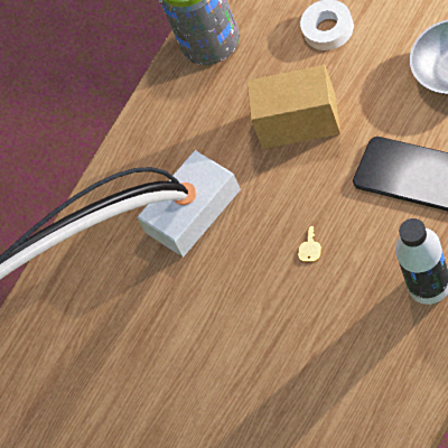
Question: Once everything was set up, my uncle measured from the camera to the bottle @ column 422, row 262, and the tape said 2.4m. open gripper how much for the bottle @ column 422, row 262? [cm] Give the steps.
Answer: Distance ~ 240.0 cm (from the question)
Opposite edges: (401, 267), (443, 253)
Span in pixels = sqrt((443 - 401)**2 + (267 - 253)**2) = 44 px
Focal length ~ 2110 px
Real span = distance * span in pixels / focal length = 240.0 * 44 / 2110 = 5.0 cm
